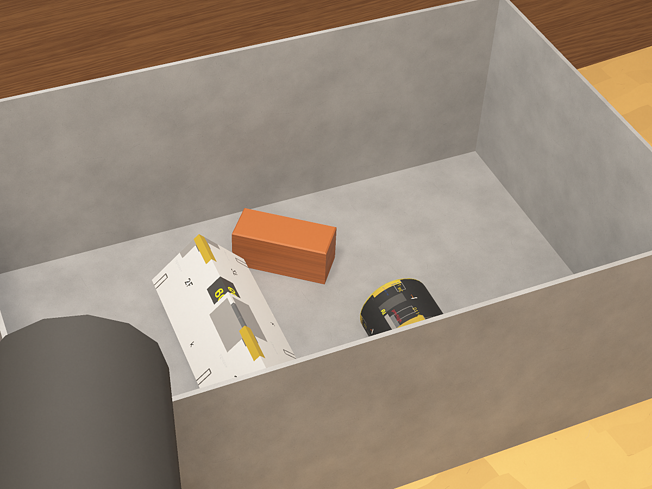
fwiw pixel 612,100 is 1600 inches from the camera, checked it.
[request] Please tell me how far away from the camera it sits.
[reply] It looks closer to 58.4 inches, so I'd double-check that 1600 inches.
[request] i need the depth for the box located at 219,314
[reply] ~42.3 inches
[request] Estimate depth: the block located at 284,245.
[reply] ~47.3 inches
